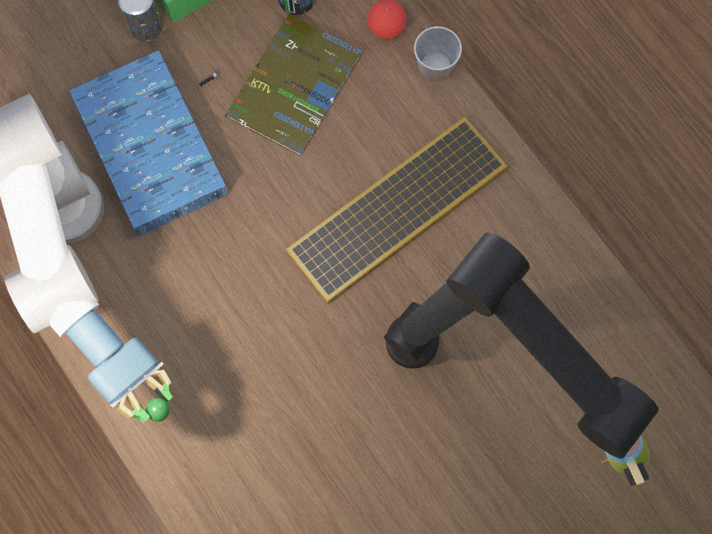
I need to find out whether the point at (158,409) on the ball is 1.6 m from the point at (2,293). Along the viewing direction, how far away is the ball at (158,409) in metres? about 2.01 m
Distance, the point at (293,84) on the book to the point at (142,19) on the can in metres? about 0.31 m
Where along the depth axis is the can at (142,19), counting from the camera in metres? about 2.33 m
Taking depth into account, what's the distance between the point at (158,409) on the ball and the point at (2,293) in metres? about 1.24 m
